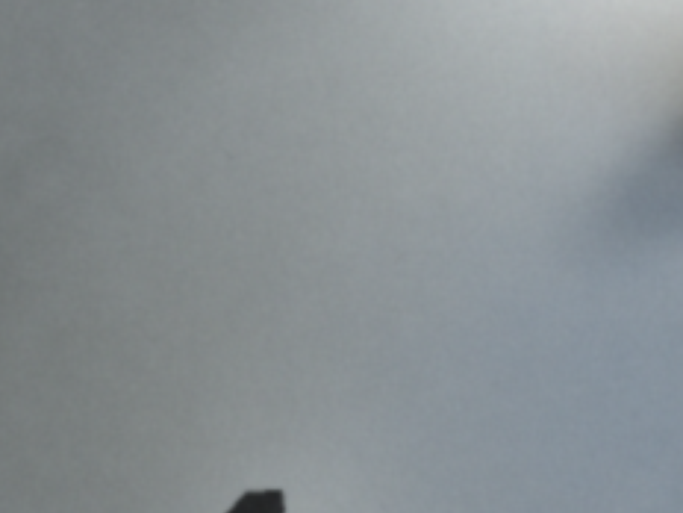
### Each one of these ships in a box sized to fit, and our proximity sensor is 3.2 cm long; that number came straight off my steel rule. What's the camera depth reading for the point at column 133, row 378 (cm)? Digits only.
44.6

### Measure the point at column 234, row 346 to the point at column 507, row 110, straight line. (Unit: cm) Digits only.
15.3

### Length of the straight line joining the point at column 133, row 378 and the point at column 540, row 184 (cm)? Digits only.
19.1

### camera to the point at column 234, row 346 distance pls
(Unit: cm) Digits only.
44.5

